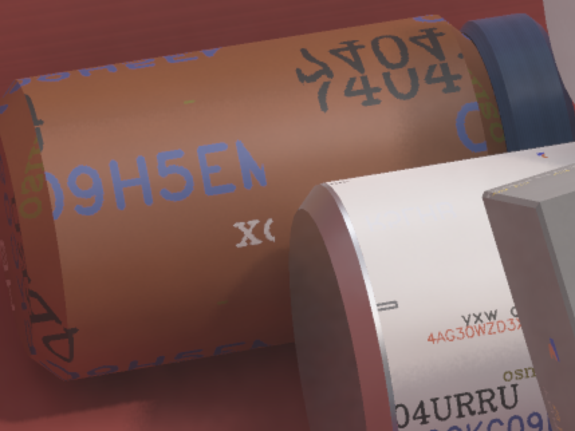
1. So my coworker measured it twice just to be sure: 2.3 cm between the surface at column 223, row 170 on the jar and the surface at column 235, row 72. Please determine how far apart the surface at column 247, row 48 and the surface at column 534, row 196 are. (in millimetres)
186 mm
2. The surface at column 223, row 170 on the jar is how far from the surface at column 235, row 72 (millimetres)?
23 mm
